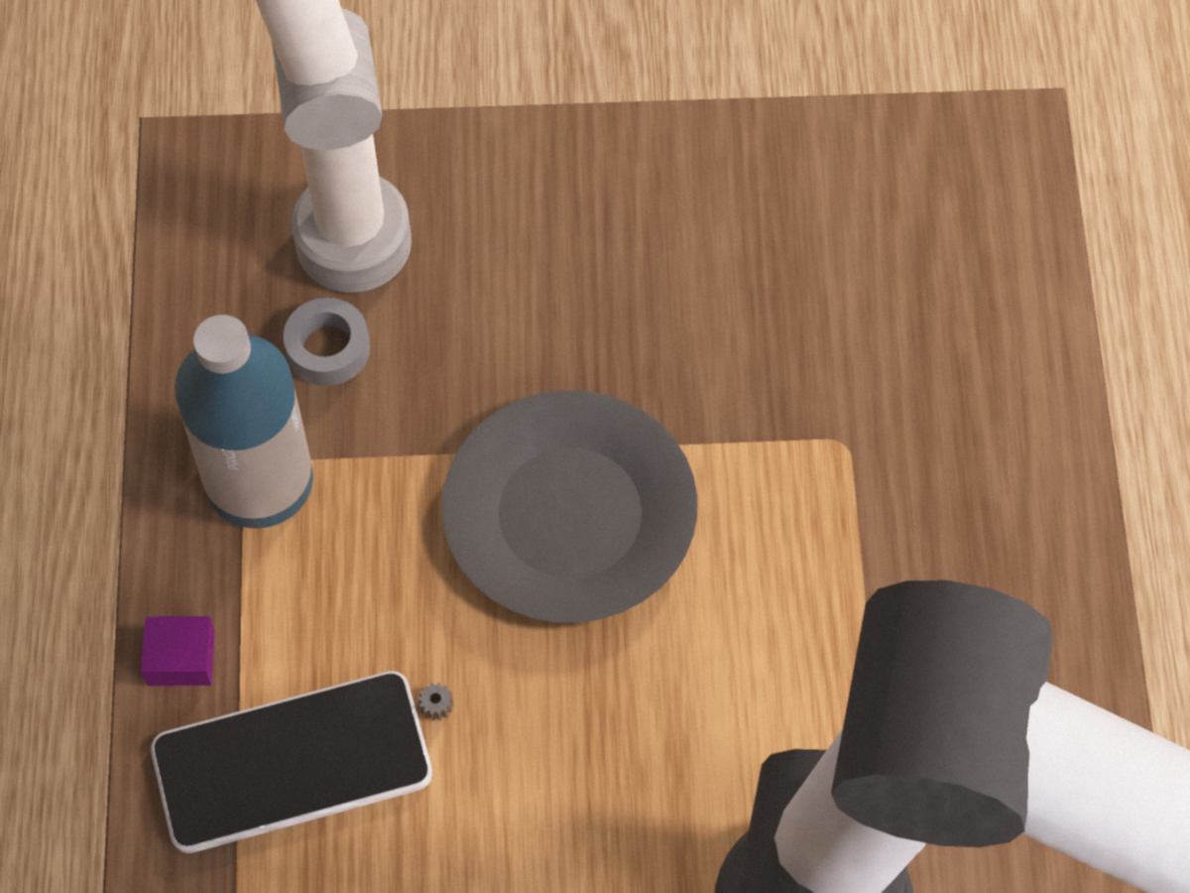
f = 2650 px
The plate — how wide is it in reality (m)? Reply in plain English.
I'd say 0.16 metres.
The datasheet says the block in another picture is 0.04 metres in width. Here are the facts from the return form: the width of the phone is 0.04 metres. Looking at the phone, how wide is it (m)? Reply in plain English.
From what you told me, 0.04 metres.
